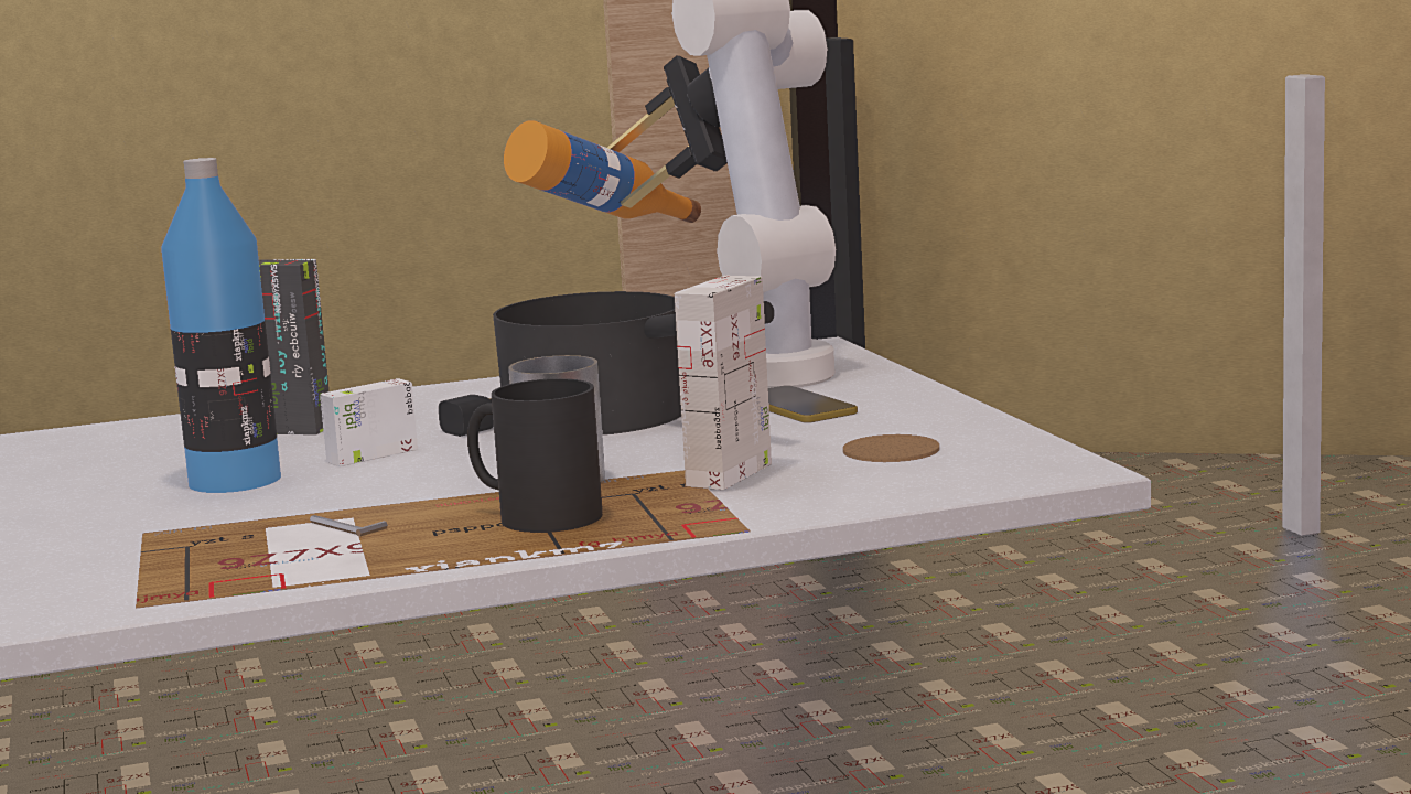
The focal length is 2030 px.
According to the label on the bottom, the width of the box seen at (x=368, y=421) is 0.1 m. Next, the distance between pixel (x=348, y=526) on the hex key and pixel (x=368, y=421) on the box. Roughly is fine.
0.3 m.
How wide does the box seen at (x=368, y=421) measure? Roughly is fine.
0.1 m.
